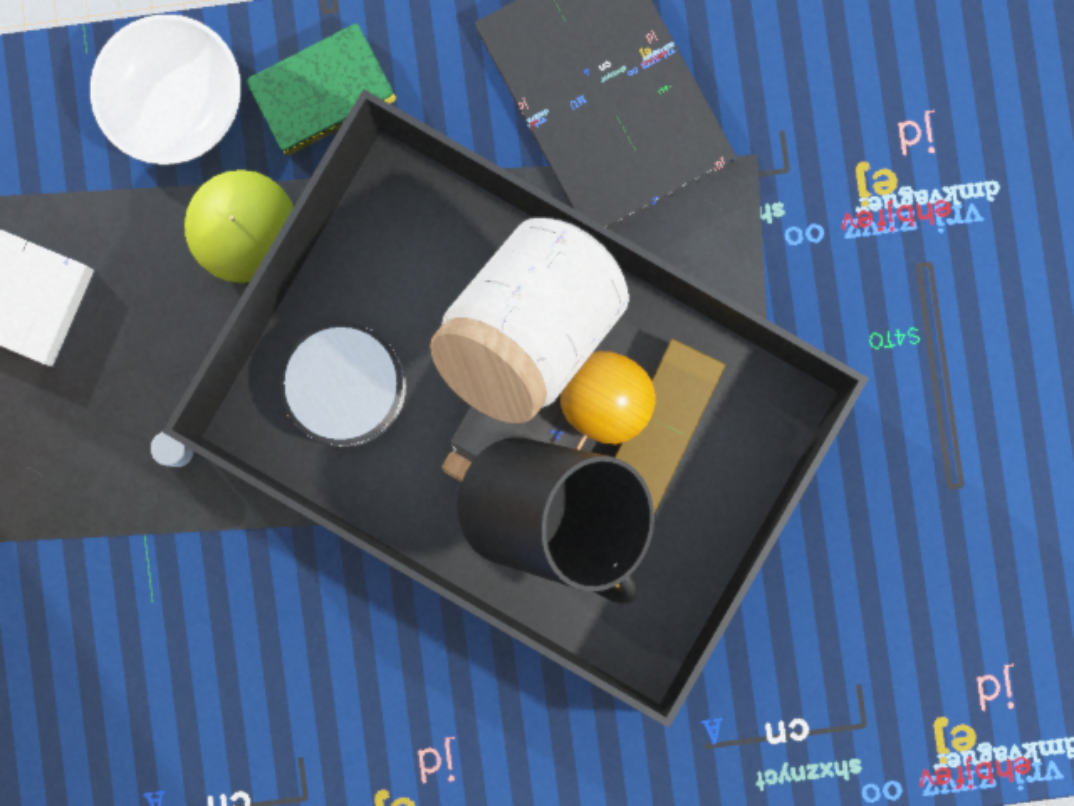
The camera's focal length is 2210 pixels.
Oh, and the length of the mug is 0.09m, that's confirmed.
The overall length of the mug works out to 0.09m.
